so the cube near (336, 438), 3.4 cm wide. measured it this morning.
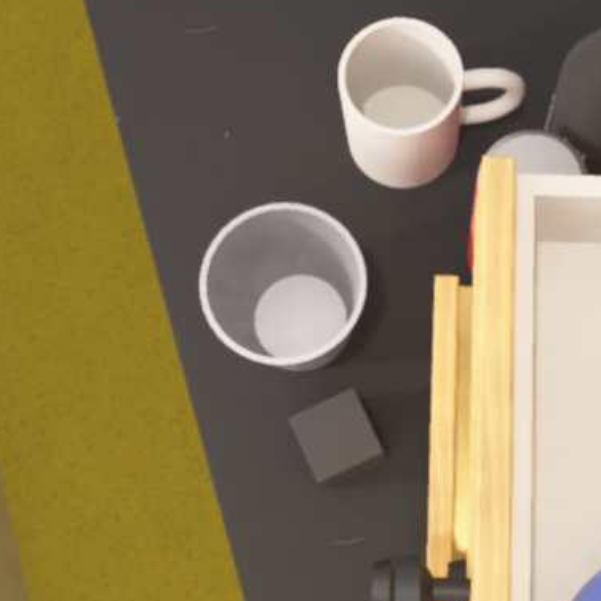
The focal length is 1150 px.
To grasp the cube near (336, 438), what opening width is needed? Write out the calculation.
Actual size ≈ 3.4 cm, as given
There's nothing to calculate: the width is 3.4 cm.
